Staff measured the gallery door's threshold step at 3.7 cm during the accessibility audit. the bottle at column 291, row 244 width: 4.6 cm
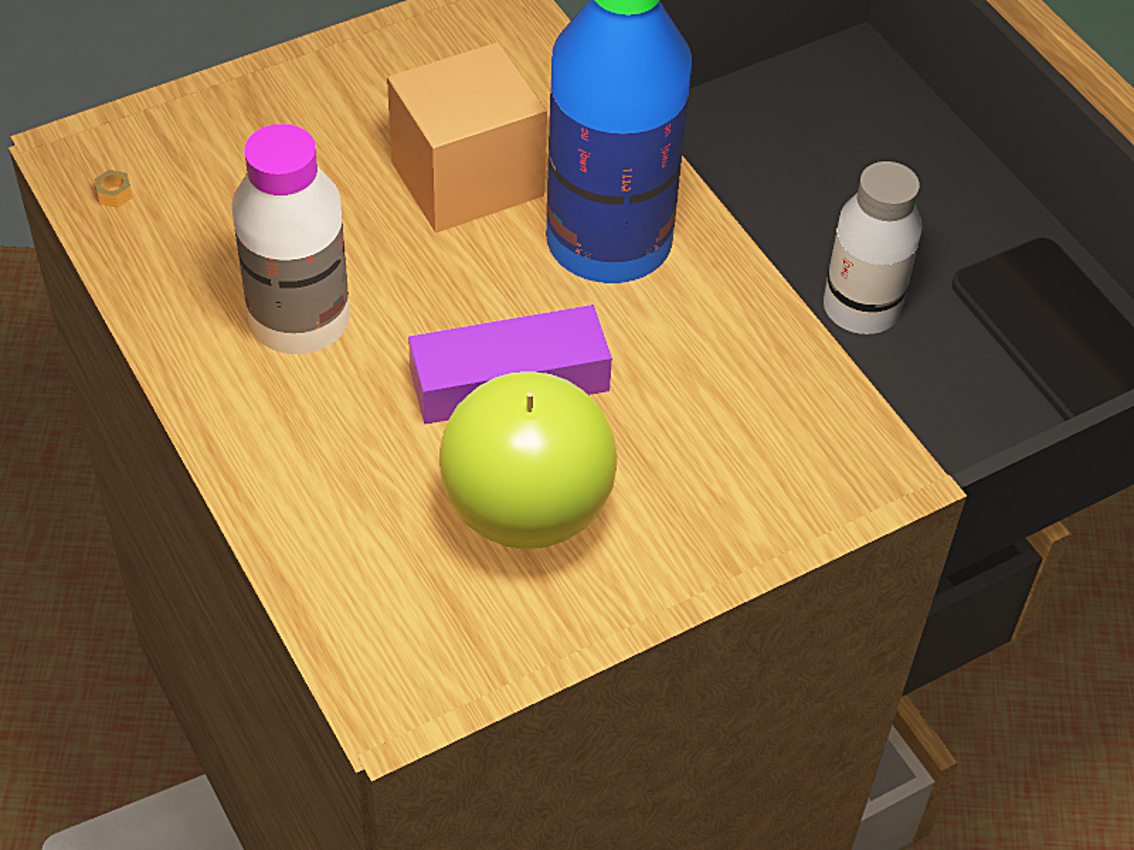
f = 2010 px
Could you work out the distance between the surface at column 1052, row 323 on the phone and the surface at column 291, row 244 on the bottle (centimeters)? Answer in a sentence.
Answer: Measured point to point, the surface at column 1052, row 323 on the phone and the surface at column 291, row 244 on the bottle are 44.6 cm apart.
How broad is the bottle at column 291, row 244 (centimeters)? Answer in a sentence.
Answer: Edge to edge, the bottle at column 291, row 244 spans 4.6 cm.
